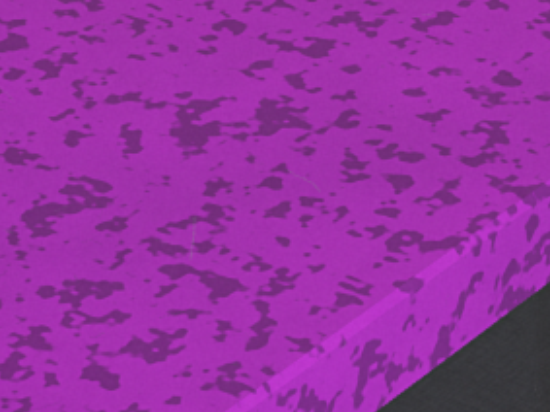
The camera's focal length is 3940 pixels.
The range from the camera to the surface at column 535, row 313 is 91.5 inches.
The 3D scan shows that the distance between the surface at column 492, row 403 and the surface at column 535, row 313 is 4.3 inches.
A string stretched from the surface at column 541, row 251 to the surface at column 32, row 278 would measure 5.5 inches.
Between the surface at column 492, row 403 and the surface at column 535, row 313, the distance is 4.3 inches.
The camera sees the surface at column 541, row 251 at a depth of 40 inches.
